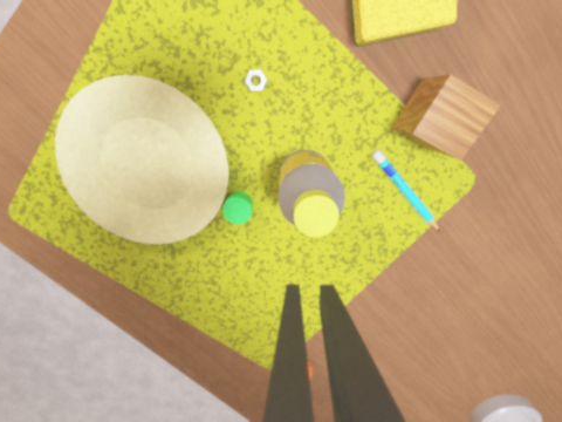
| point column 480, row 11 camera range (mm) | 253 |
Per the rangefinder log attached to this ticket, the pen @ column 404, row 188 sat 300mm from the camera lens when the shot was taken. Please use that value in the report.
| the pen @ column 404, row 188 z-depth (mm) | 300 |
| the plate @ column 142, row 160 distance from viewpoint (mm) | 298 |
